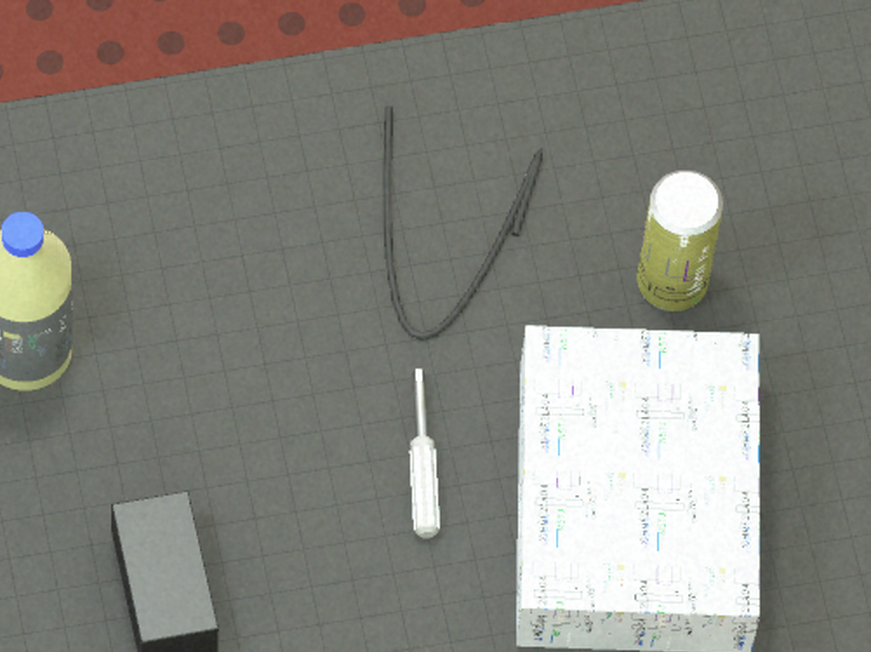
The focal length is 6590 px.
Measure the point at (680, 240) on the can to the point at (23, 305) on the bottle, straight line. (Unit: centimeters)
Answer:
about 48 centimeters
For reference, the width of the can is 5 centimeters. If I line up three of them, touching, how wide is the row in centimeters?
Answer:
15 centimeters
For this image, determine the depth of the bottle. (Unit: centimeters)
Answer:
about 458 centimeters
